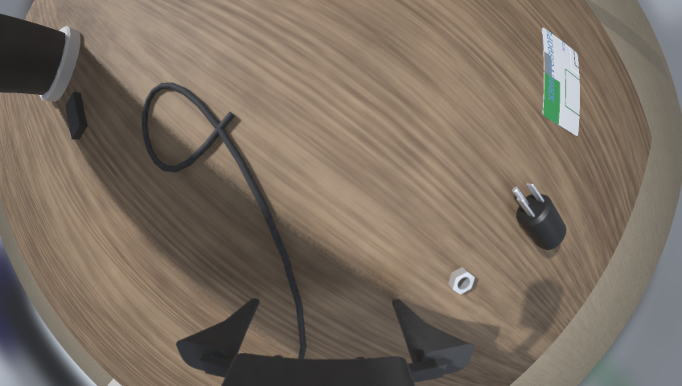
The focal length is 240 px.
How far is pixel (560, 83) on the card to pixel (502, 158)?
Just about 10.2 cm.

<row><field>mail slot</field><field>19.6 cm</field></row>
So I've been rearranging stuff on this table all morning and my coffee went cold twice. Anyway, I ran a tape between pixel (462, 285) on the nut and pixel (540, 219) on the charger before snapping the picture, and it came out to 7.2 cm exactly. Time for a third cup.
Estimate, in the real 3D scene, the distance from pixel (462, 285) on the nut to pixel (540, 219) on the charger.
Straight line: 7.2 cm.

